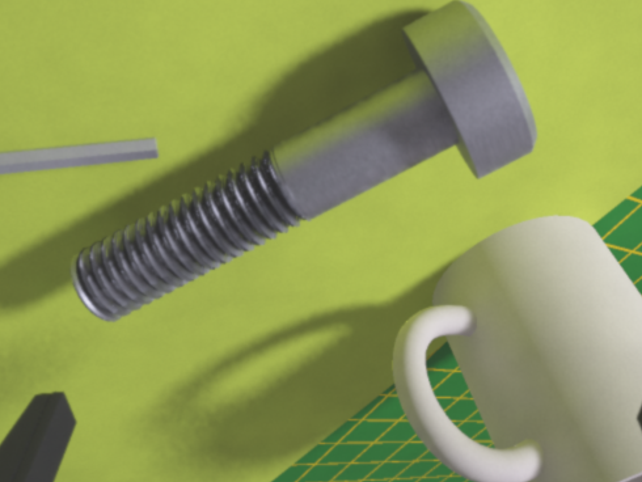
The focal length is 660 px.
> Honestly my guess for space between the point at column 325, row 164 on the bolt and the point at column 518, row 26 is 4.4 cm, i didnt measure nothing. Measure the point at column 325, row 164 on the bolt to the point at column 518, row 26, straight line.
They're about 6.3 cm apart.
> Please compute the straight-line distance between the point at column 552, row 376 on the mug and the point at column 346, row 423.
Close to 14.6 cm.
